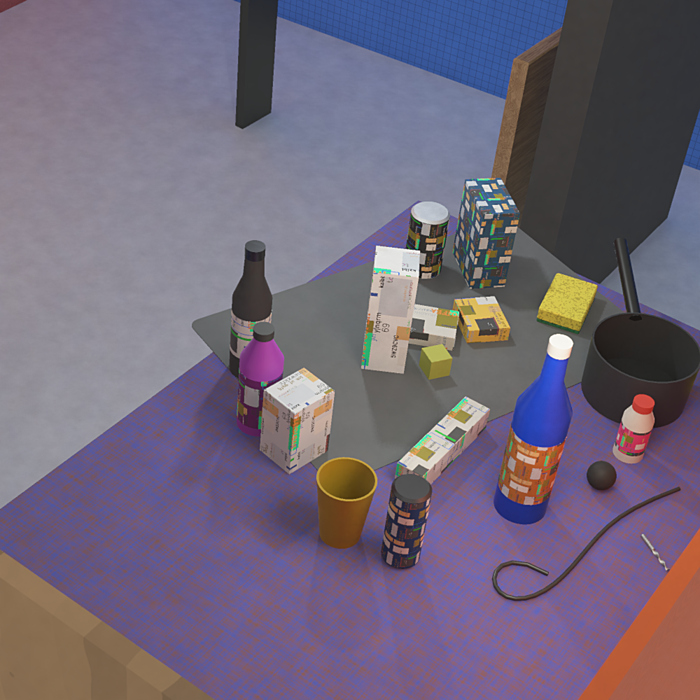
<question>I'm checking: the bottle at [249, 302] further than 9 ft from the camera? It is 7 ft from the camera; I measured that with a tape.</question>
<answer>no</answer>
